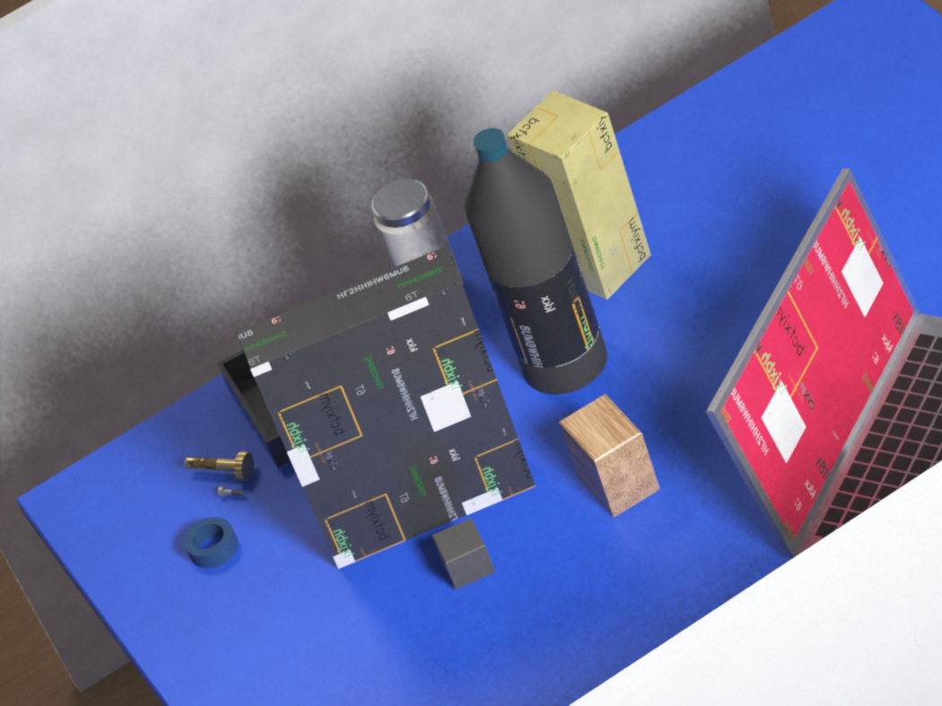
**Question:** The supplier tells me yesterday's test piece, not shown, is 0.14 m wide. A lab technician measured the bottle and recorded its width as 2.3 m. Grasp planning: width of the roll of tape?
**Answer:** About 0.05 m

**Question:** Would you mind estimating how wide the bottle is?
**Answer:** It looks closer to 0.09 m, so I'd double-check that 2.3 m.

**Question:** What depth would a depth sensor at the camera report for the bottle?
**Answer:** About 3.22 m

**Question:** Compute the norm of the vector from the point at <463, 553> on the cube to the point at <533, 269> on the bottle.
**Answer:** About 0.28 m

